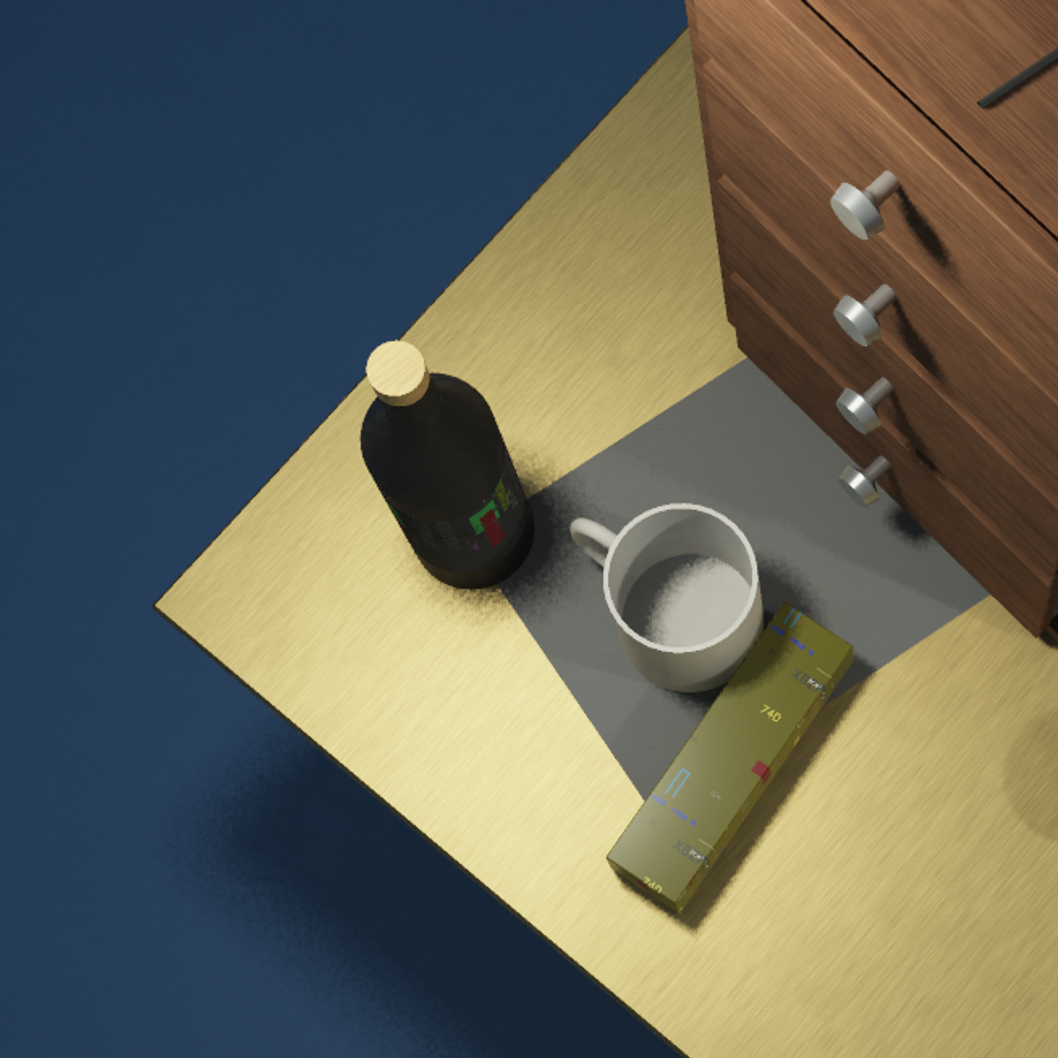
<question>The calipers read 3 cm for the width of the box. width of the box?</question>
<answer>3 cm</answer>
